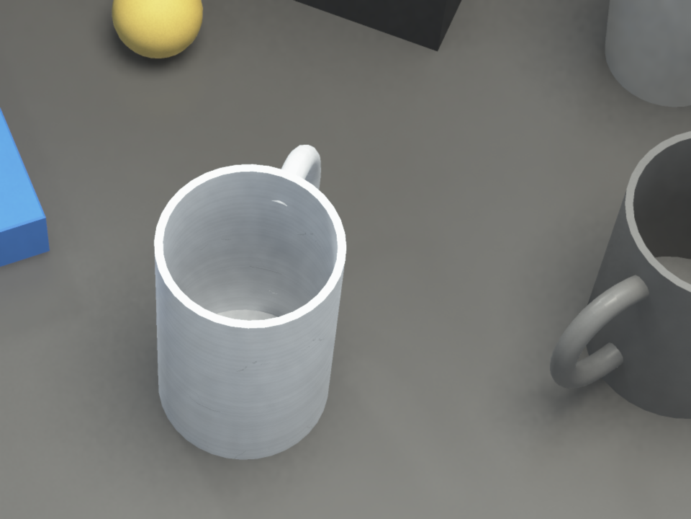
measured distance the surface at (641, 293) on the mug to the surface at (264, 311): 16.1 cm
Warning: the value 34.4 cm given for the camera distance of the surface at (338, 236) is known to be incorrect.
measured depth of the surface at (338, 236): 72.6 cm
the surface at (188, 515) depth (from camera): 78.2 cm
